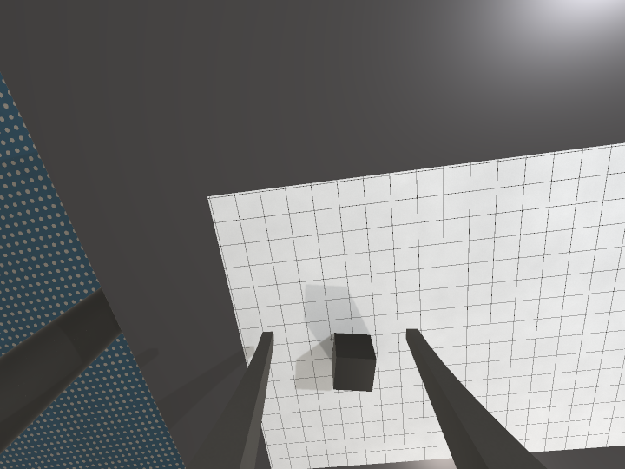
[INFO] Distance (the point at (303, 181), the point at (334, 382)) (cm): 16.4
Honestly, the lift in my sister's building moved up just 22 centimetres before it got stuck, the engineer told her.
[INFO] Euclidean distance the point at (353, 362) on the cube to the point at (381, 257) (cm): 8.7
